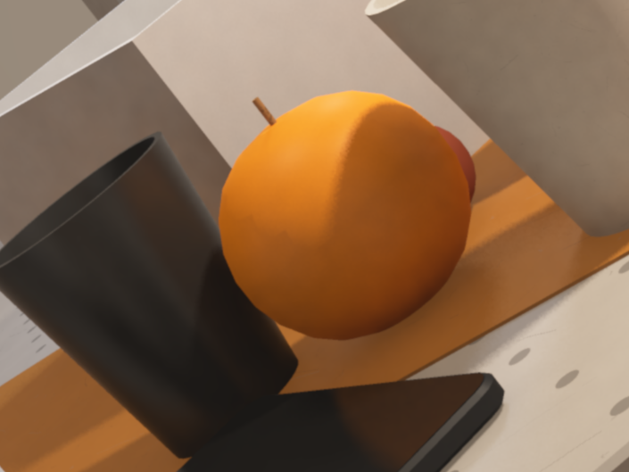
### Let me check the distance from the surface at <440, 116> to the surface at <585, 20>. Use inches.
9.5 inches

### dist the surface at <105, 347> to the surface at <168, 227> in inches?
1.8 inches

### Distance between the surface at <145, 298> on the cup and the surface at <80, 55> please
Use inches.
16 inches

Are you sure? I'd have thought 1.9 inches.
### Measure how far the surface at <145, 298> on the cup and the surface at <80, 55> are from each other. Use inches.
16 inches

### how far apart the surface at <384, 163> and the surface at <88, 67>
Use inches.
8 inches

